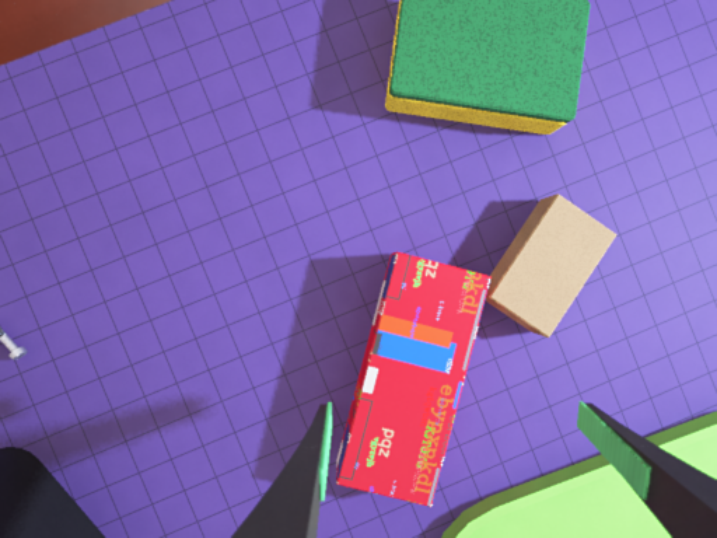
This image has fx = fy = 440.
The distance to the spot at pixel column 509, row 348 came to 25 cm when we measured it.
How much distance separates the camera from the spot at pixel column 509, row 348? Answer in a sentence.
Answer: That's 25 cm.
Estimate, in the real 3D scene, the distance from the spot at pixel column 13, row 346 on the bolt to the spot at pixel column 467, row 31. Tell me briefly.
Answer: 28.8 cm
